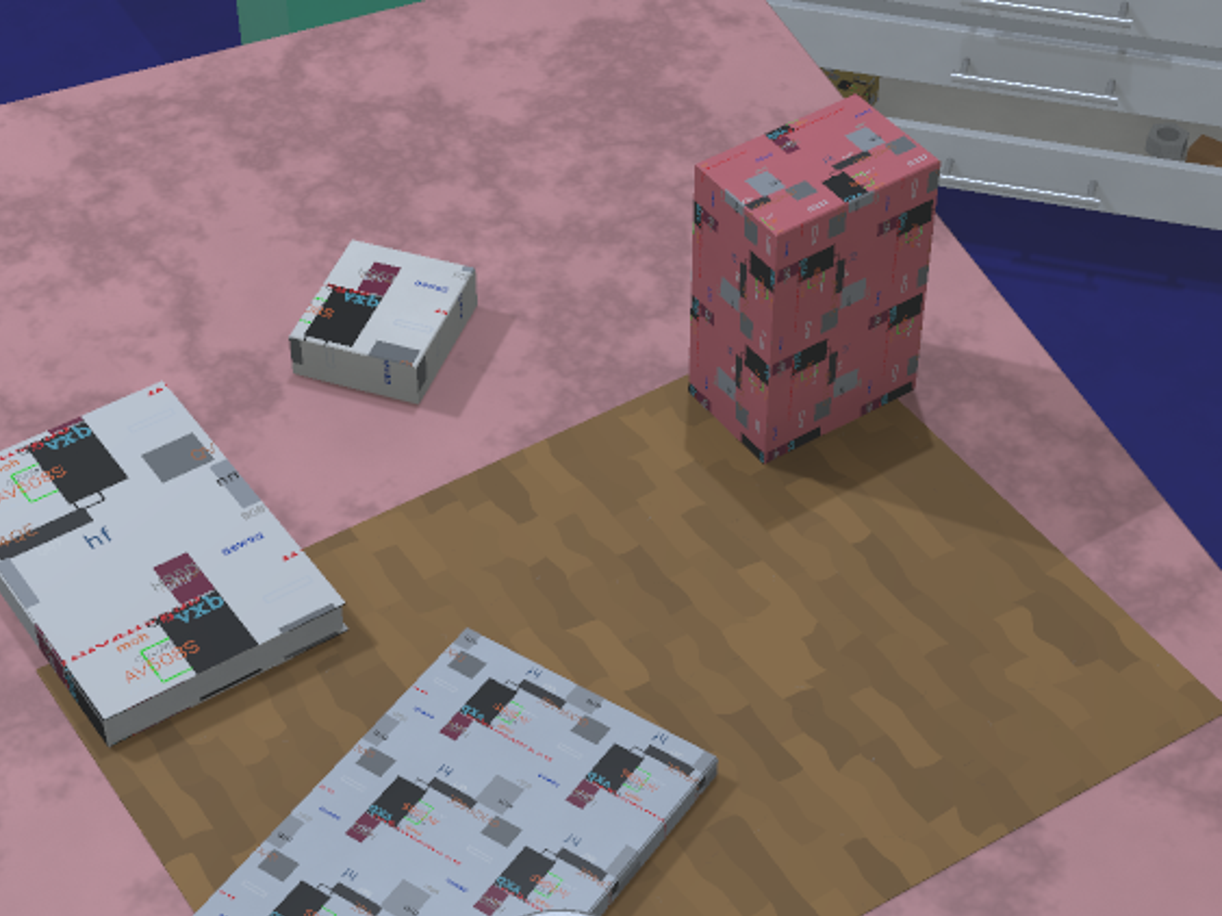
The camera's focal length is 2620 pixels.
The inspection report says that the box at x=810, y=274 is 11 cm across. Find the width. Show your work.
Actual size = 11.0 cm (as stated)
There's nothing to calculate: the width is 11.0 cm.
